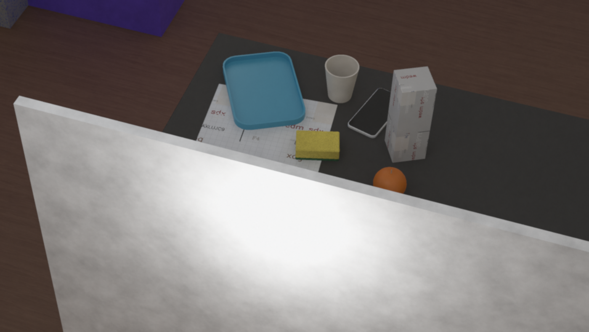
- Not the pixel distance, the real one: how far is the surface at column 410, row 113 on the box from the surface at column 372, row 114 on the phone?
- As the crow flies, the surface at column 410, row 113 on the box to the surface at column 372, row 114 on the phone is 0.7 ft.
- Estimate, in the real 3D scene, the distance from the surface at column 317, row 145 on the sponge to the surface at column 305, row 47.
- The vector from the surface at column 317, row 145 on the sponge to the surface at column 305, row 47 has a length of 4.2 ft.
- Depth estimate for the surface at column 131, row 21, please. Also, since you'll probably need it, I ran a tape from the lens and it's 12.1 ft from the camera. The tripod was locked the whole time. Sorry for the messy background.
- The distance from the camera to the surface at column 131, row 21 is 12.1 ft.
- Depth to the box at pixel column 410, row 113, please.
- The box at pixel column 410, row 113 has a depth from the camera of 7.8 ft.
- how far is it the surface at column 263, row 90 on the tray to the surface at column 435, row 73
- A straight line from the surface at column 263, row 90 on the tray to the surface at column 435, row 73 would be 3.8 ft long.
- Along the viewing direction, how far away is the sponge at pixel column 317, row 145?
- The range from the camera to the sponge at pixel column 317, row 145 is 8 ft.
